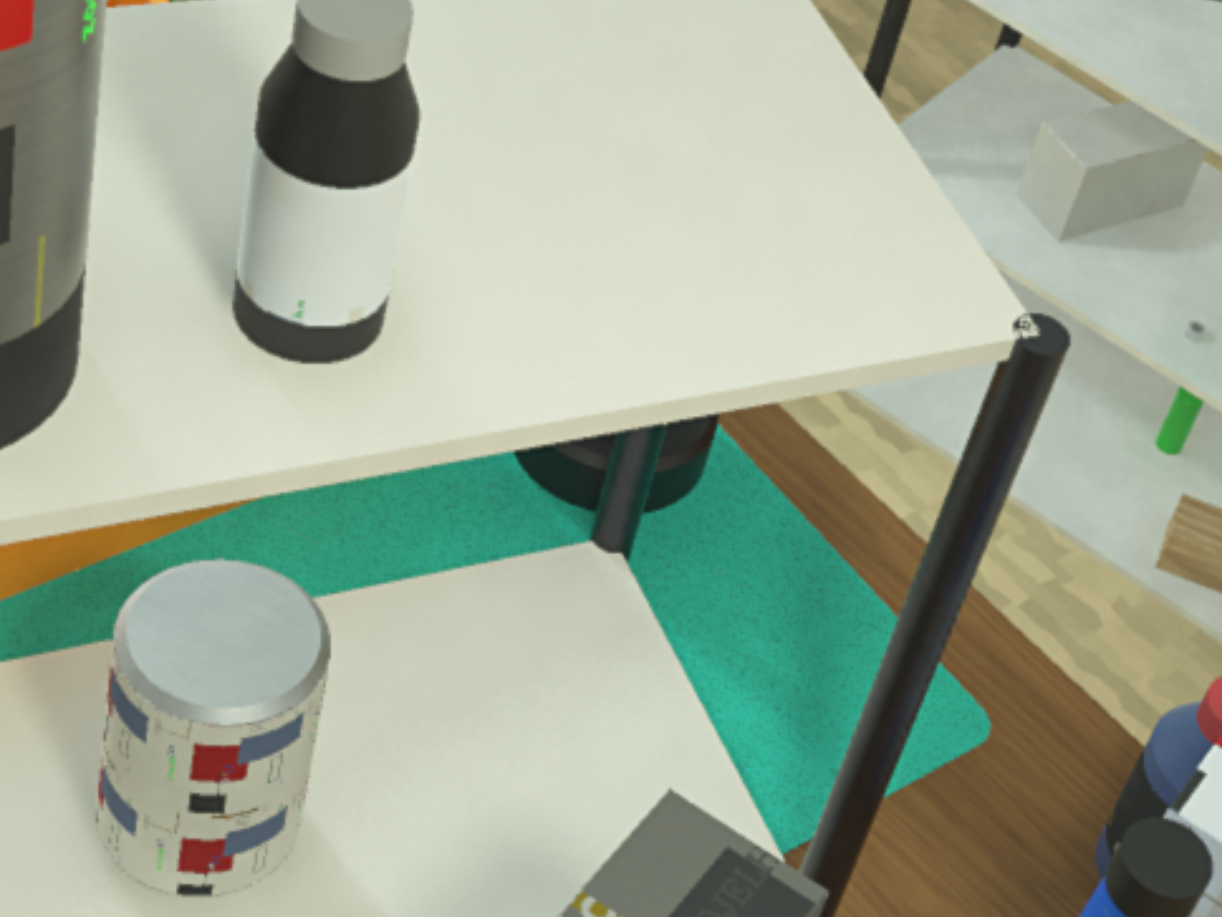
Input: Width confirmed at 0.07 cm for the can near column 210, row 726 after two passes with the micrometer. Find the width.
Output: It looks closer to 0.07 m, so I'd double-check that 0.07 cm.
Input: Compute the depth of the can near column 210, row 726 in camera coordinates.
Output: 0.922 m
